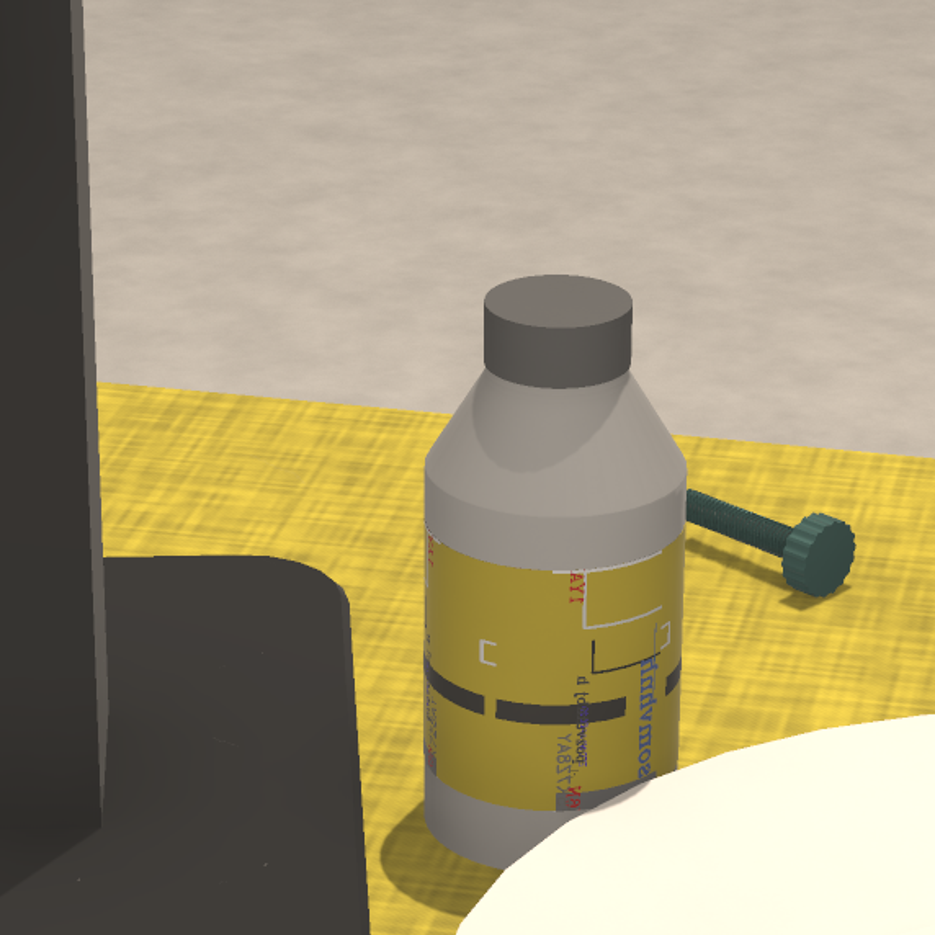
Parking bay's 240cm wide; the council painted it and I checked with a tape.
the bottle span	11.4cm
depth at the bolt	95.8cm
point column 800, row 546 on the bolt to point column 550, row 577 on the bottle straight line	15.7cm
